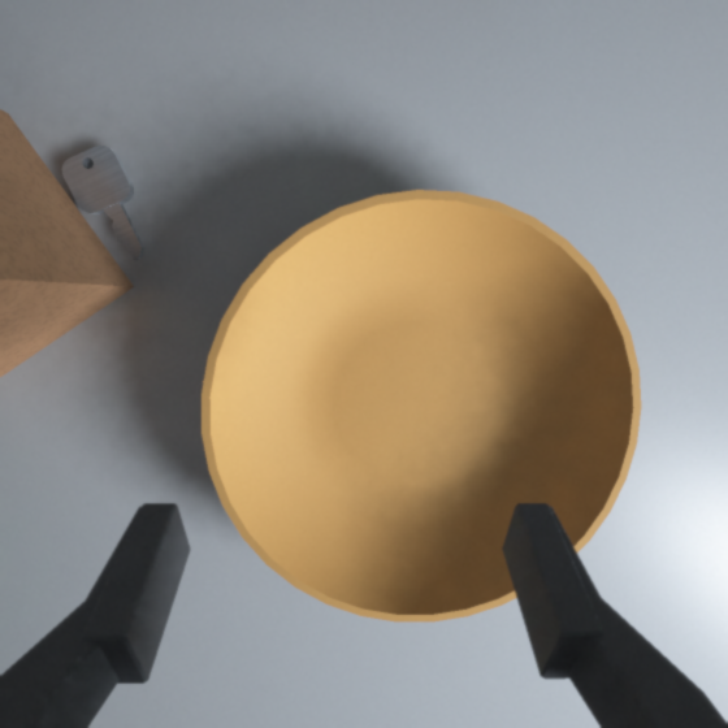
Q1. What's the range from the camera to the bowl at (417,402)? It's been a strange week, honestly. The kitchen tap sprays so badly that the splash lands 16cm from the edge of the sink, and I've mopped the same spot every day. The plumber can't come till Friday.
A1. 19.1cm

